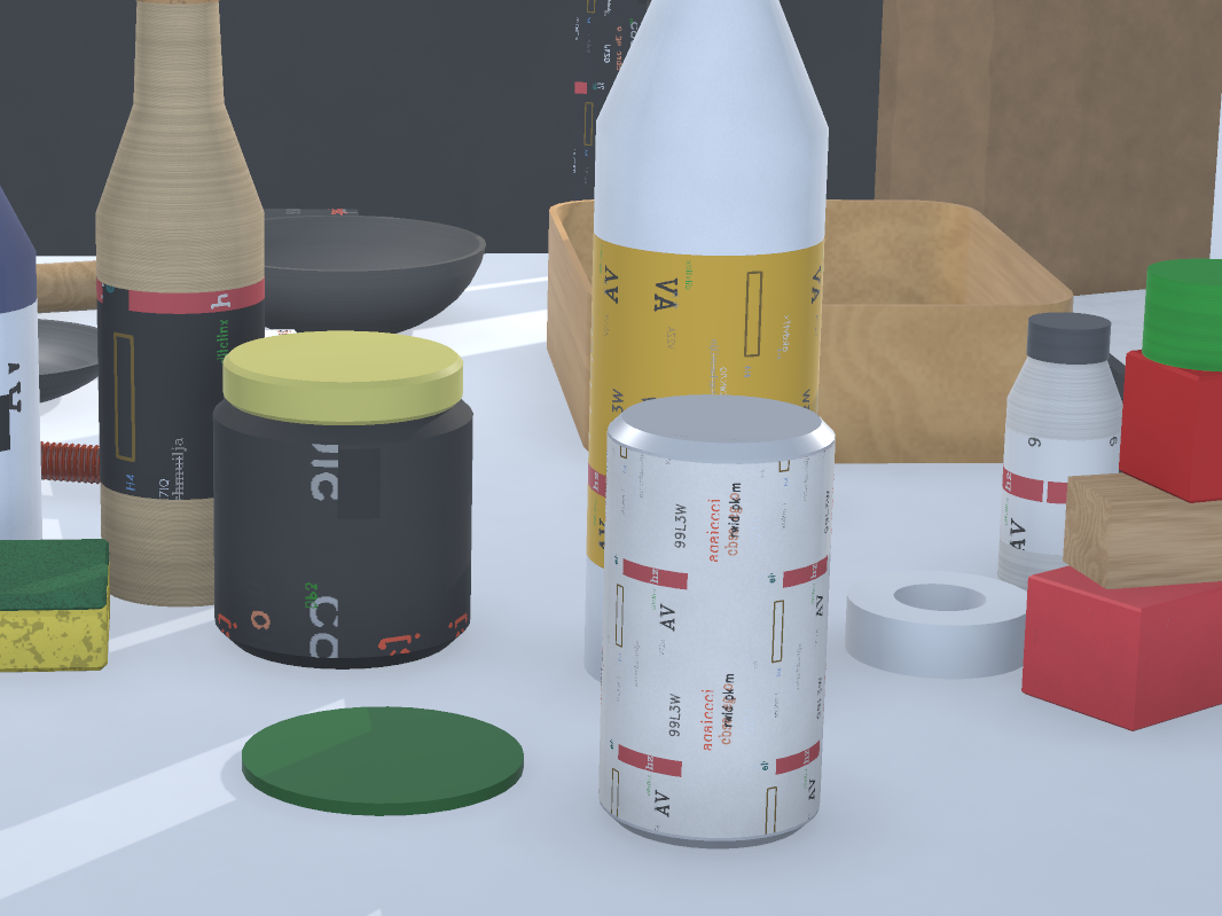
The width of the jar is 8.8 cm.
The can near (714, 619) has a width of 6.5 cm.
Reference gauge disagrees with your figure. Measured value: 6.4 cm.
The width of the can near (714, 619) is 6.4 cm.
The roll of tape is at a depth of 107.8 cm.
